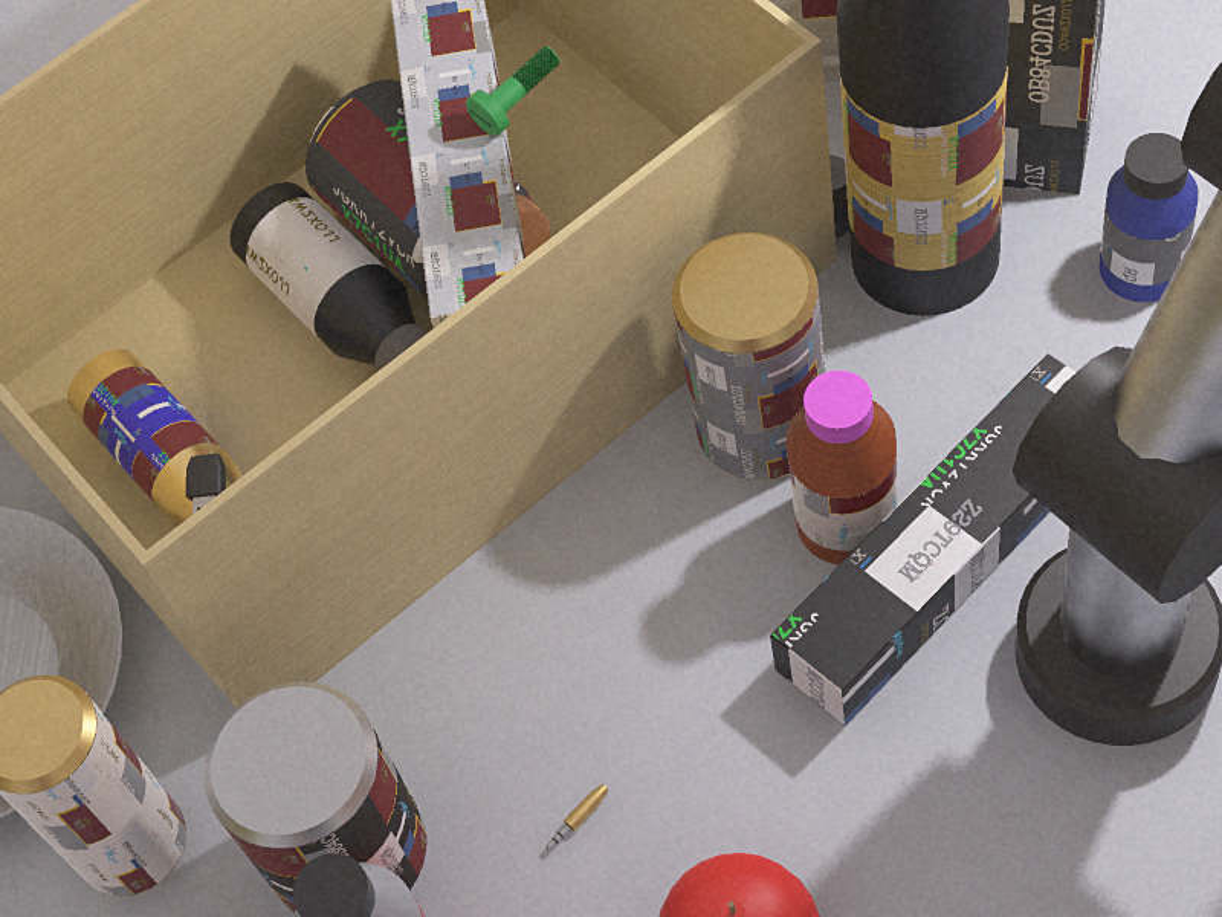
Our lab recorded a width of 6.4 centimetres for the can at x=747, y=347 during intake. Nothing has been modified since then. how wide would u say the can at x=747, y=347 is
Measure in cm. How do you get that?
Real size ≈ 6.4 cm (as stated)
Answer: 6.4 cm
